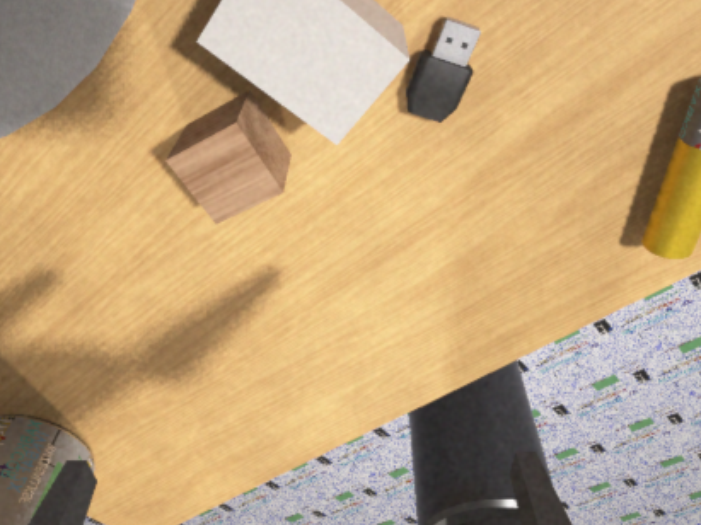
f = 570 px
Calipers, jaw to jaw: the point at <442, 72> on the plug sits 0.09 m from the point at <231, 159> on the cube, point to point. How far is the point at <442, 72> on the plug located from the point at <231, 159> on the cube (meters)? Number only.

0.09

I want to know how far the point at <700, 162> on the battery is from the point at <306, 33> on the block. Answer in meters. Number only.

0.17

